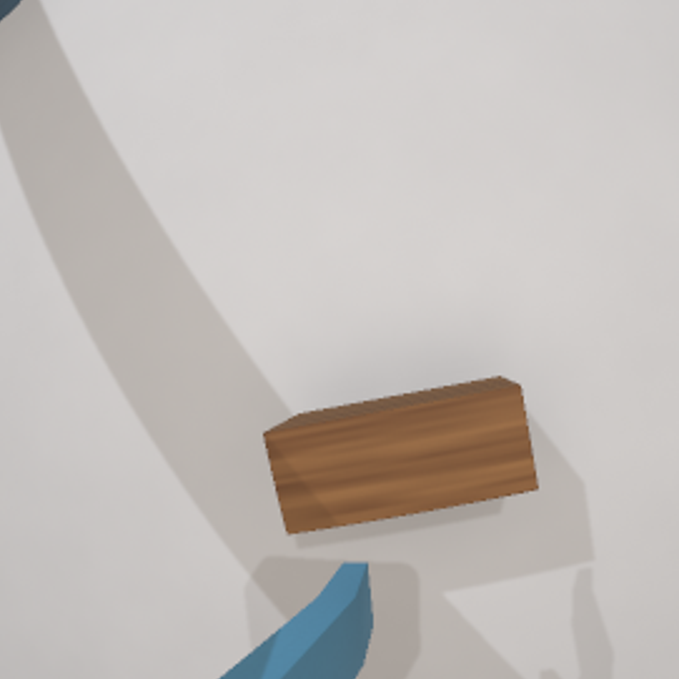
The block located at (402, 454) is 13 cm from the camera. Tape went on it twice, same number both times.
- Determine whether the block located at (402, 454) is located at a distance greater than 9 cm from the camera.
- yes
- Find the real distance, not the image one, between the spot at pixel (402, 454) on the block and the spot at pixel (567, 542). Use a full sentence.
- The vector from the spot at pixel (402, 454) on the block to the spot at pixel (567, 542) has a length of 7 cm.
